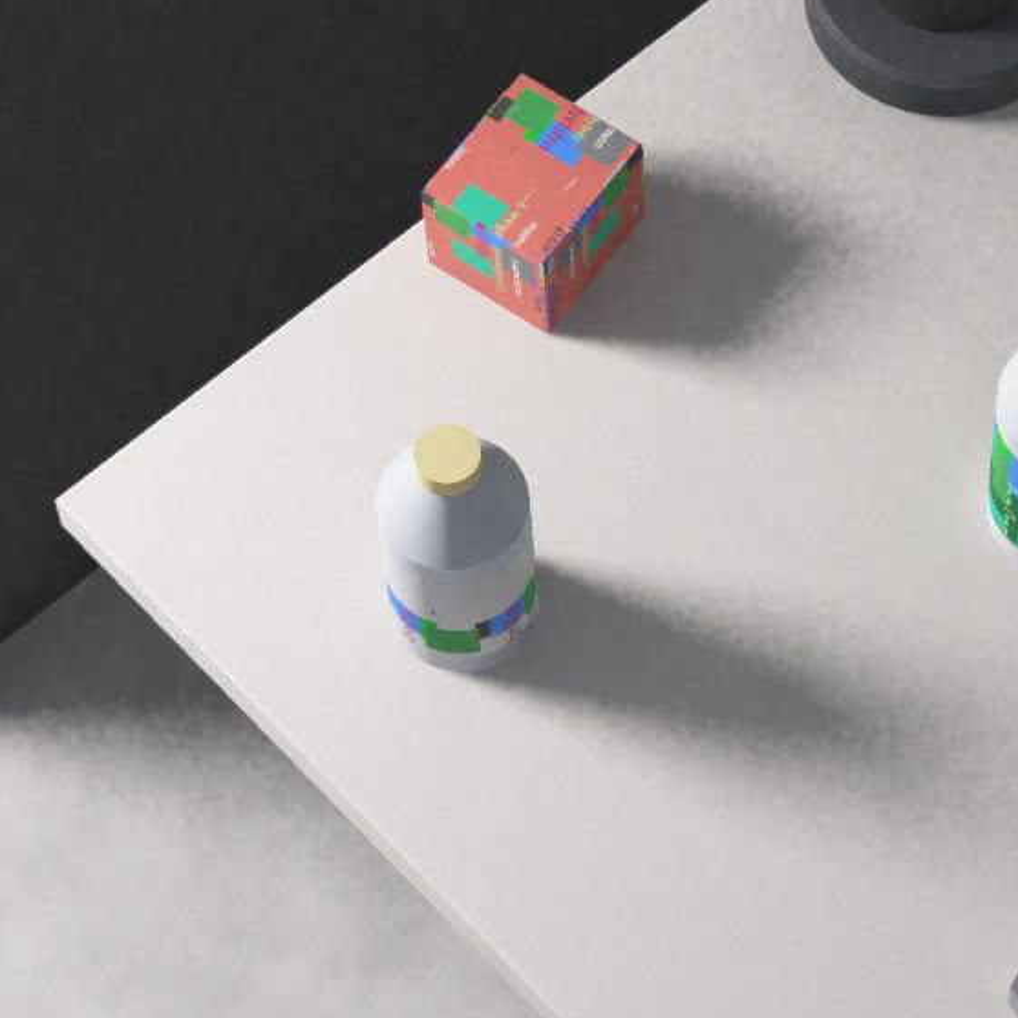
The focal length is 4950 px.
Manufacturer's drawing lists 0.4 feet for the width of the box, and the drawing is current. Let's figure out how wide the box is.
0.4 feet
